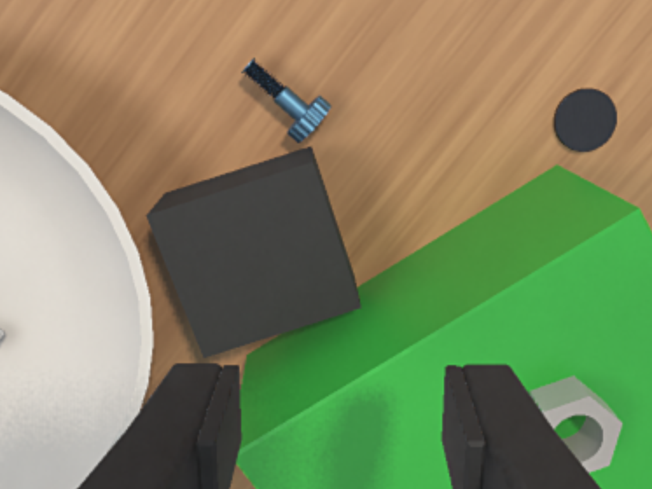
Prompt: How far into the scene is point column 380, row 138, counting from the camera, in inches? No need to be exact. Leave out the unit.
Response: 8

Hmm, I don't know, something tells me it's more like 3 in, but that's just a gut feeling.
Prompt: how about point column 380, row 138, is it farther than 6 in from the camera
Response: Yes.

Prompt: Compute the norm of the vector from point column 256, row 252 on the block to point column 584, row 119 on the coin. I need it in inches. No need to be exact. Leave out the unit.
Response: 4

